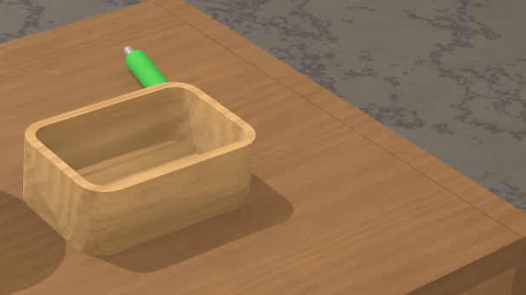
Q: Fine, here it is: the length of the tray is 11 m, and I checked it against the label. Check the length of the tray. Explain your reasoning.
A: 11 m can't be right, so I'll go by the picture.
Depth ≈ 69.2 cm
Opposite edges: (25, 203), (254, 132)
Apparent size = √((254 - 25)² + (203 - 132)²) = 240 px
Focal length ≈ 1560 px
Real size = depth · apparent size / focal length = 69.2 · 240 / 1560 = 10.6 cm
